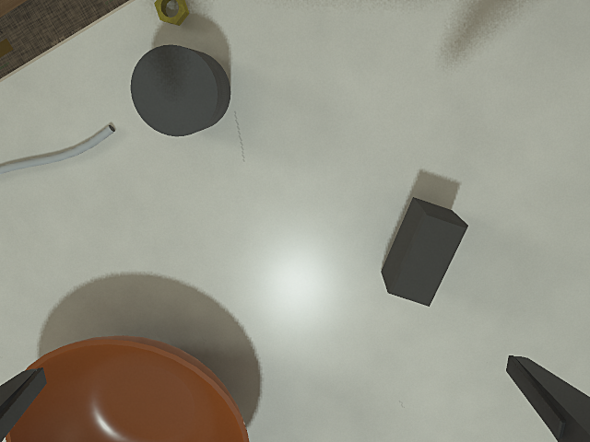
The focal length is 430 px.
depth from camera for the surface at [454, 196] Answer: 226 millimetres.
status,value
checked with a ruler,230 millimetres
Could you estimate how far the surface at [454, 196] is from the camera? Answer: According to the information above, 230 millimetres.
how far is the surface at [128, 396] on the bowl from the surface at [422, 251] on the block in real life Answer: I get 205 millimetres.
